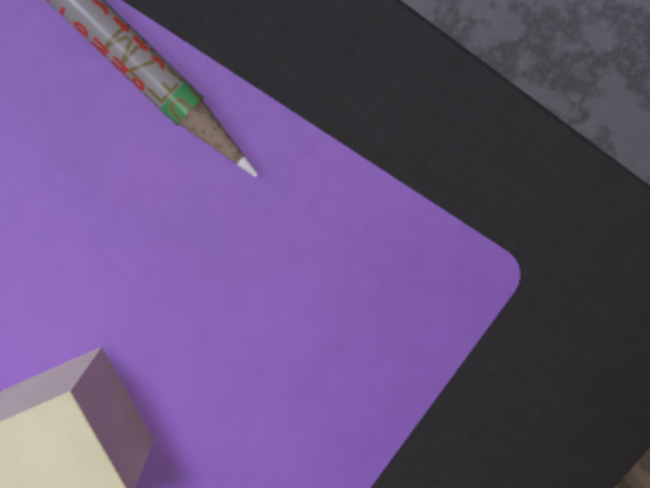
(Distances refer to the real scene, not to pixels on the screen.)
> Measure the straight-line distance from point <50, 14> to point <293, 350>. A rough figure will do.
I get 19 cm.
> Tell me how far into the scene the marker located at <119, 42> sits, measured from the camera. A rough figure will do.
Its depth is about 34 cm.
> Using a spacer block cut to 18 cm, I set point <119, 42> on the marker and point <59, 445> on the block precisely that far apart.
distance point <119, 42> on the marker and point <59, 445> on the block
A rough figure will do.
It's 18 cm, as stated.
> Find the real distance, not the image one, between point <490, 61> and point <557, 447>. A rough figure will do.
It comes to 88 cm.
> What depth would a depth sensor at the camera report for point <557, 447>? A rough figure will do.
The depth is 42 cm.
